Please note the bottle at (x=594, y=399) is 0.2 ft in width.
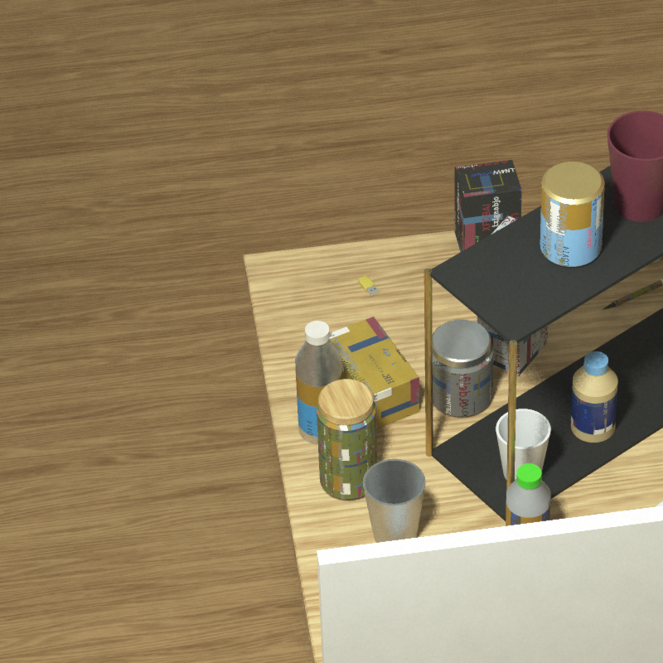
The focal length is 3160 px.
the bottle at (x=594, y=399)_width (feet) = 0.2
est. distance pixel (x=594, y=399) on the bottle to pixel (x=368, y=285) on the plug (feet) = 1.5
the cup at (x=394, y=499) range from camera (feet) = 14.2
